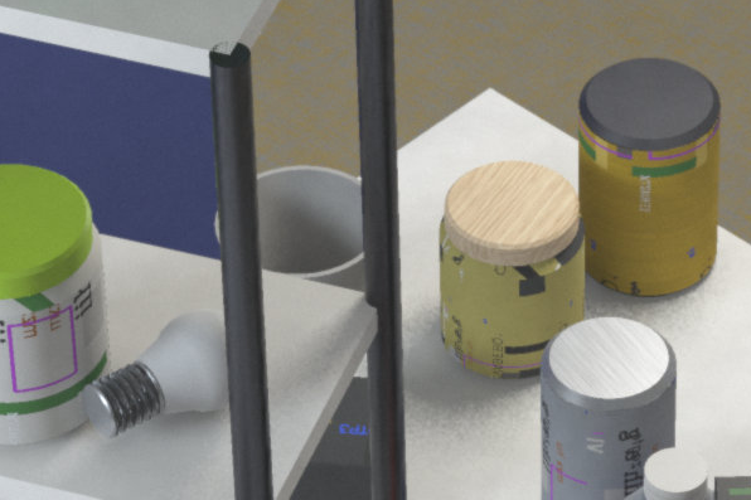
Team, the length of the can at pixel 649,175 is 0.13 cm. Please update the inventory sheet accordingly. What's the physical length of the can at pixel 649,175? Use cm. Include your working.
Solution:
0.13 cm can't be right, so I'll go by the picture.
Distance from the camera ≈ 260.9 cm
Opposite edges: (649, 58), (649, 296)
Size in pixels = 296 − 58 = 238 px
Focal length ≈ 4970 px
Physical size = distance from the camera × size in pixels ÷ focal length = 260.9 × 238 ÷ 4970 = 12.5 cm
